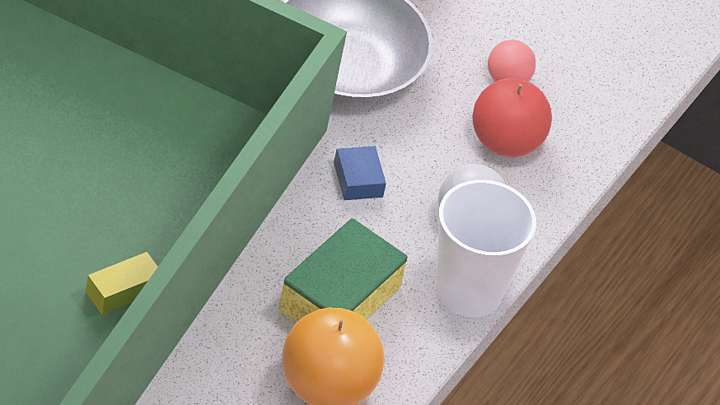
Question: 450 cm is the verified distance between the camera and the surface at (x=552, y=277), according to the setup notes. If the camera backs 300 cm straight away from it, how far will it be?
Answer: 750 cm.

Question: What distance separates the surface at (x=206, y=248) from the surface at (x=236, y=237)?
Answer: 8 cm.

